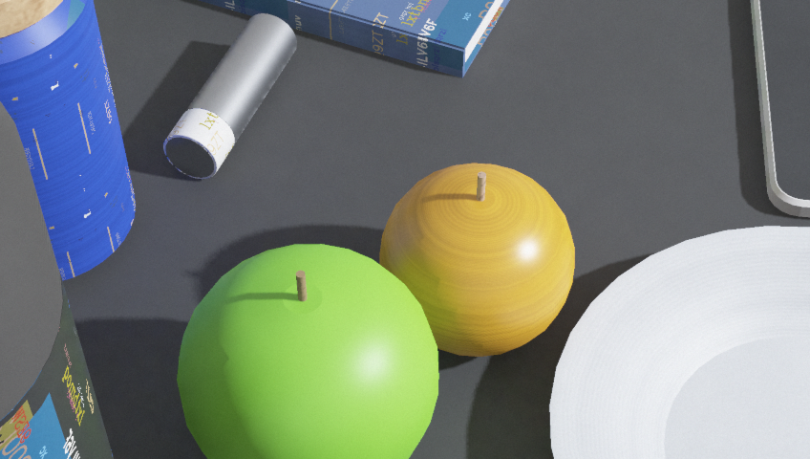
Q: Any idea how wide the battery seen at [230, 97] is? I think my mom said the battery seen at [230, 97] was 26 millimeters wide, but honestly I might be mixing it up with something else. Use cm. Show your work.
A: Depth ≈ 50.7 cm
Edge pixels: (207, 79), (255, 111)
Span in the image = sqrt((255 - 207)^2 + (111 - 79)^2) = 58 px
Focal length ≈ 1410 px
True span = depth * span in the image / focal length = 50.7 * 58 / 1410 = 2.1 cm
